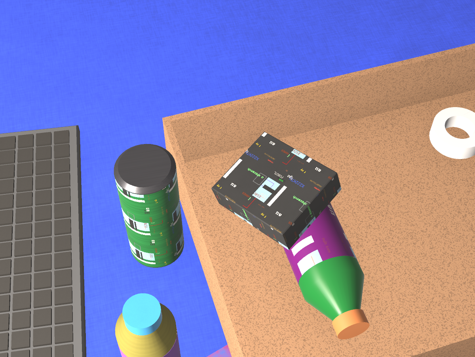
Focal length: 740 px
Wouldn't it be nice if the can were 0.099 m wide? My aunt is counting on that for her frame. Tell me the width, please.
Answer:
0.051 m
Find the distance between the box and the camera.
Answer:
0.672 m
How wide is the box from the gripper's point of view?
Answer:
0.093 m
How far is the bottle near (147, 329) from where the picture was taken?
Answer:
0.574 m
